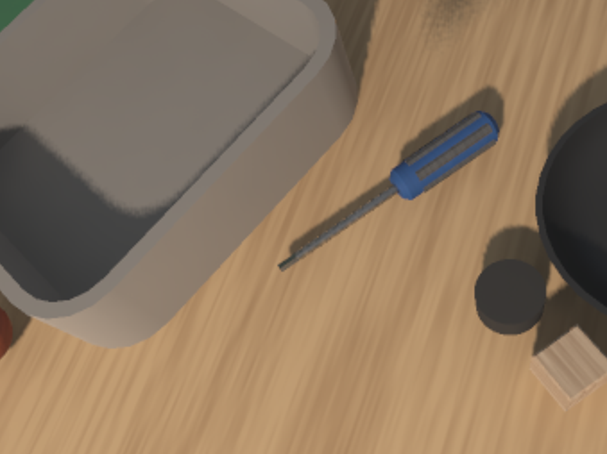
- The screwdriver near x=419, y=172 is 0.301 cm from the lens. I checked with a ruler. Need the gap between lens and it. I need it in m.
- That 0.301 cm doesn't fit this picture. I'd estimate 0.301 m.
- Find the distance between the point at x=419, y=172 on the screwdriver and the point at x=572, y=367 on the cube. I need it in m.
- Close to 0.115 m.
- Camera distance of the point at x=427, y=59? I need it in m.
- Its depth is about 0.353 m.
